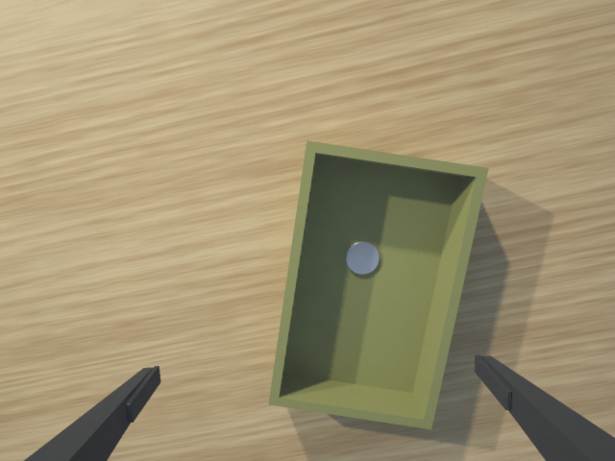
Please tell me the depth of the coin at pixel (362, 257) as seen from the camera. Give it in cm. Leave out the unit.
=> 25.1
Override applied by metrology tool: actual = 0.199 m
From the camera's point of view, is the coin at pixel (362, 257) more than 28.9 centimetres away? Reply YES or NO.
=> NO
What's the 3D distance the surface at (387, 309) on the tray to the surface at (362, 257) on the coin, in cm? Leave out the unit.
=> 3.1
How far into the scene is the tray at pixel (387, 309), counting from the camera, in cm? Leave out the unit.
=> 20.5
